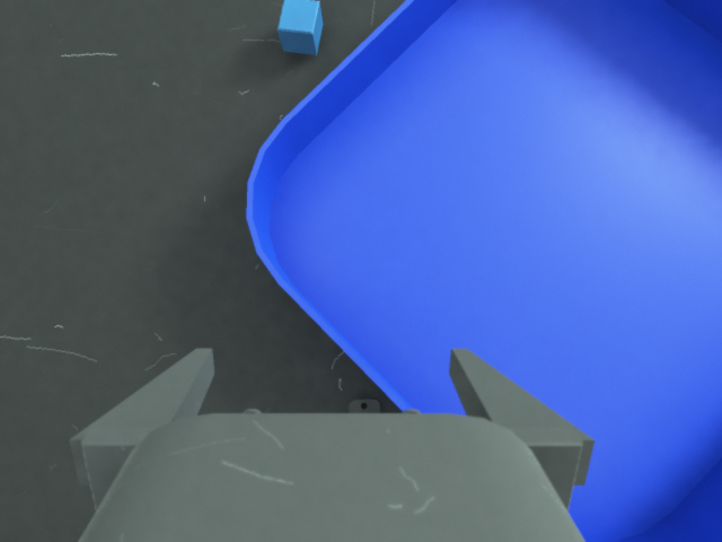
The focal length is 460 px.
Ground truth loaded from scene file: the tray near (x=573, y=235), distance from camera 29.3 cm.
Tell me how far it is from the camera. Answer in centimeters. 29.3 cm
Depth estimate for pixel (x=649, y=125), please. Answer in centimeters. 30.3 cm
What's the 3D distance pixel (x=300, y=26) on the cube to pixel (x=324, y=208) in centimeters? 11.8 cm
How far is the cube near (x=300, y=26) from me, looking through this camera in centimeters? 29.5 cm
